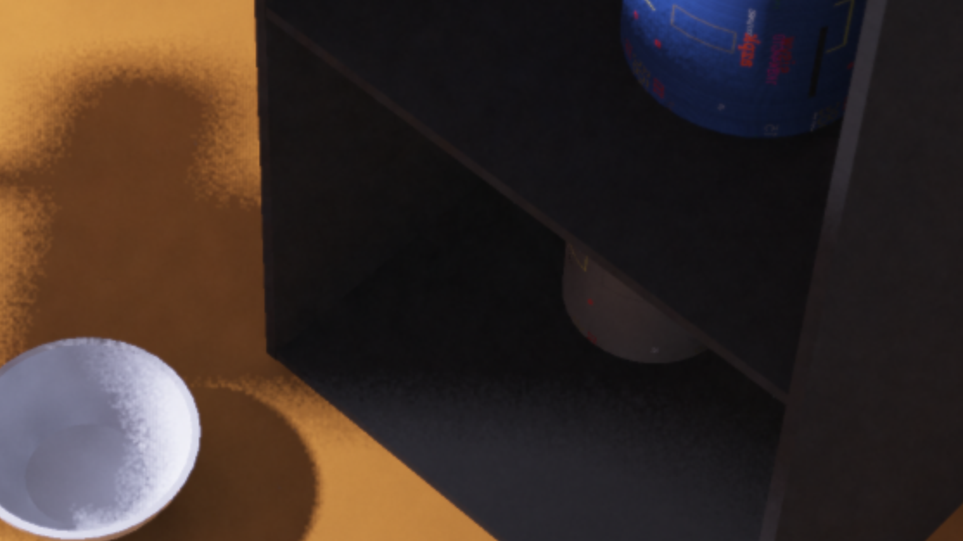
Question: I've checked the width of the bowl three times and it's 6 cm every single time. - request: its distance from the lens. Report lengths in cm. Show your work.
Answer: Physical span: about 6.0 cm (as stated)
Opposite edges: (1, 518), (160, 359)
Apparent span = sqrt((160 - 1)^2 + (518 - 359)^2) = 225 px
Focal length: about 2950 px
Distance = focal length * physical span / apparent span = 2950 * 6.0 / 225 = 78.7 cm
